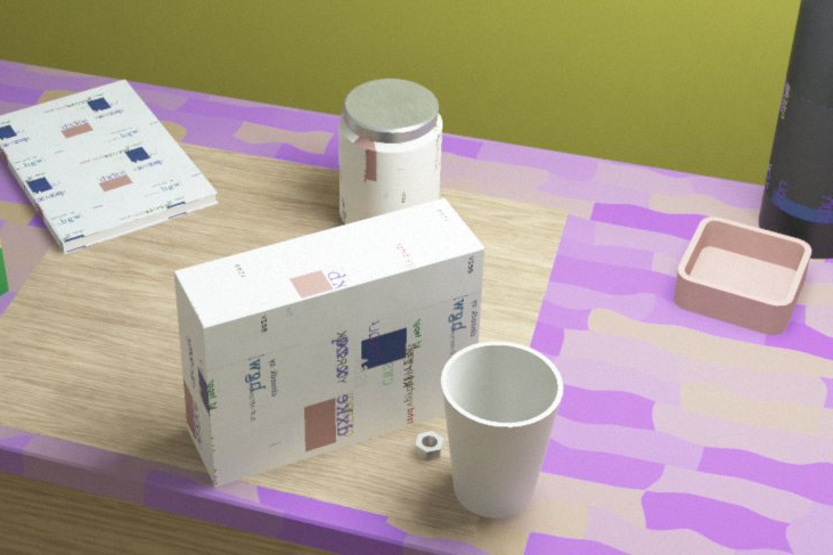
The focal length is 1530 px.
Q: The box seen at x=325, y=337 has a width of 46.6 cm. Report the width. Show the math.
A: Real size = 46.6 cm (your figure)
No estimate is needed, so the answer is 46.6 cm.
